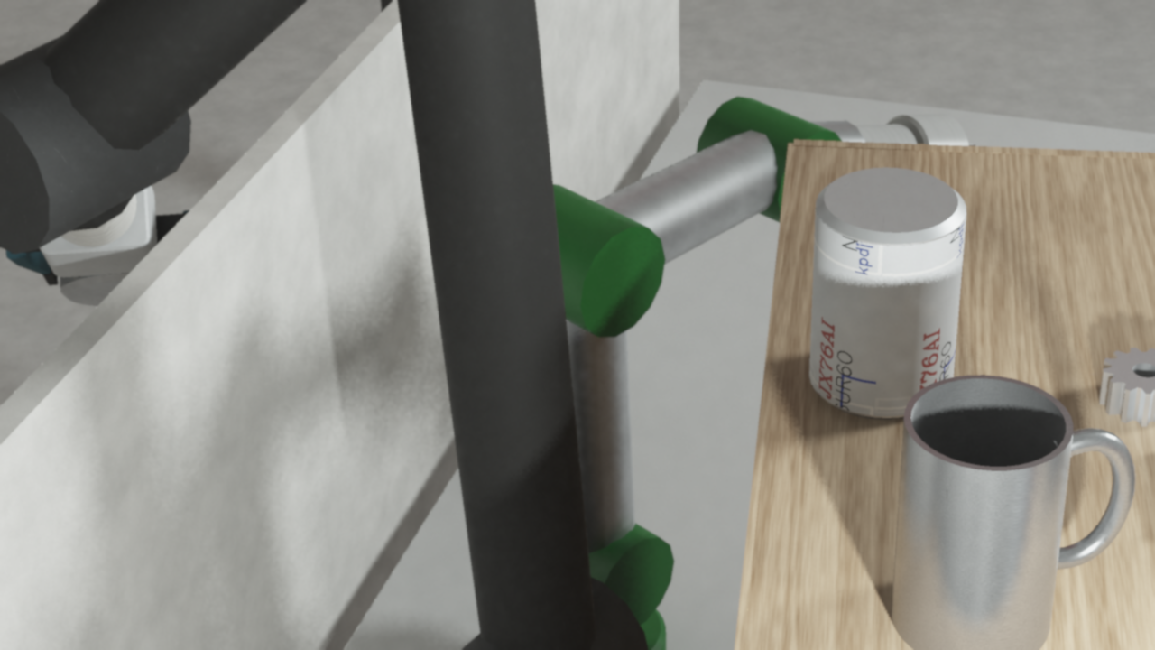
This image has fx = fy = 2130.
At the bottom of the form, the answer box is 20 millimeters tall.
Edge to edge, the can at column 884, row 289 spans 73 millimeters.
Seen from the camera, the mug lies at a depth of 880 millimeters.
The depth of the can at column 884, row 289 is 1039 millimeters.
